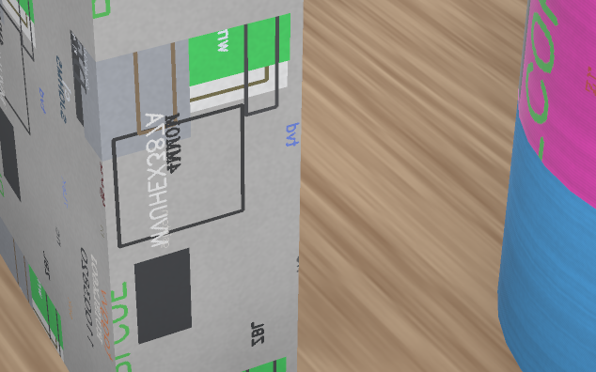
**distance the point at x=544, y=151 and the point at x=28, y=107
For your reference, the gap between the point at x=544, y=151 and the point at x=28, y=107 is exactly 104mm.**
104mm.

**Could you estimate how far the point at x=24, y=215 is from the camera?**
363mm.

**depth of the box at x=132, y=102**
293mm.

